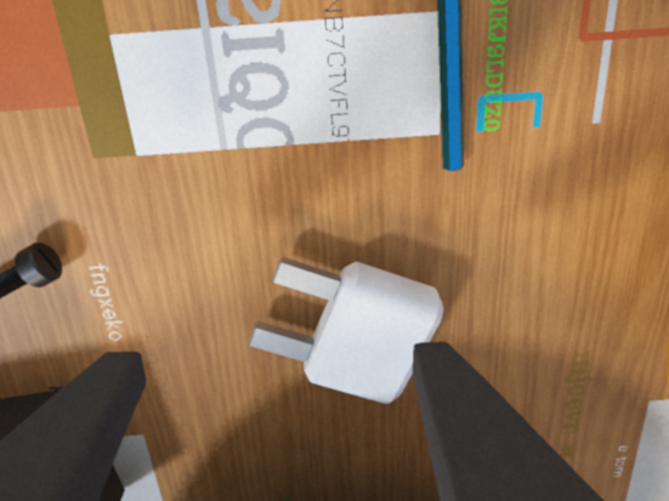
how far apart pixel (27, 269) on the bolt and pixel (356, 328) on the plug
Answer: About 8.8 centimetres
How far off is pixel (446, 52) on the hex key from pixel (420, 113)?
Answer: About 1.6 centimetres
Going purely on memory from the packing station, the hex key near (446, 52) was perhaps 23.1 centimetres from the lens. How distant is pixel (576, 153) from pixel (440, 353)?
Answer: About 6.9 centimetres
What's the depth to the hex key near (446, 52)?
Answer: About 13.2 centimetres
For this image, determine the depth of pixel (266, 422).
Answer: About 18.5 centimetres
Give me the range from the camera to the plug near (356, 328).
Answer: About 15.2 centimetres
